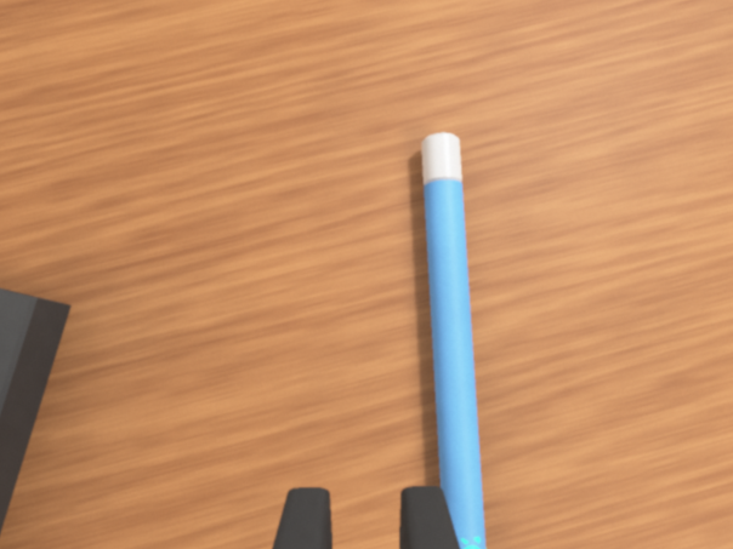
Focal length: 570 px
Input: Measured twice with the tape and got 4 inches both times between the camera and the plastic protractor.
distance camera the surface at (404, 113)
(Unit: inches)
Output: 7.2 inches
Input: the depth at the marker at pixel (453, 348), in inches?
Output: 6.4 inches
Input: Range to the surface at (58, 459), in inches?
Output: 6.5 inches
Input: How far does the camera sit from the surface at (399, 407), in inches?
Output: 6.7 inches
